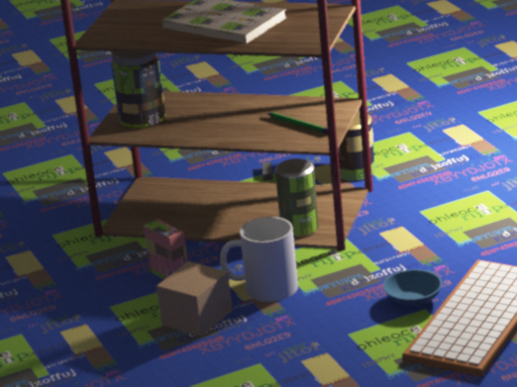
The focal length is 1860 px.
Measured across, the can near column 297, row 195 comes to 6cm.
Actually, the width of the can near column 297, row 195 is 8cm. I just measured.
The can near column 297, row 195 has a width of 8cm.
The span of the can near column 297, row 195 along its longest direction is 17cm.
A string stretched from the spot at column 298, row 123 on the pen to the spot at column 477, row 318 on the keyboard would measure 63cm.
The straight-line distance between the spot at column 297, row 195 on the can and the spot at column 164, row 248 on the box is 31cm.
